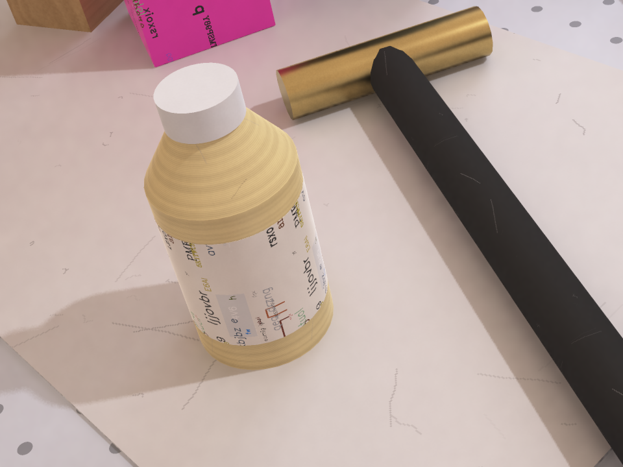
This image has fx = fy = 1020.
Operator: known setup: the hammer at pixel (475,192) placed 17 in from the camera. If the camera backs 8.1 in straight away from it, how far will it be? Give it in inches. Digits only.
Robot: 25.1
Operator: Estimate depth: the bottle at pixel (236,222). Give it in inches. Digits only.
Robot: 14.2
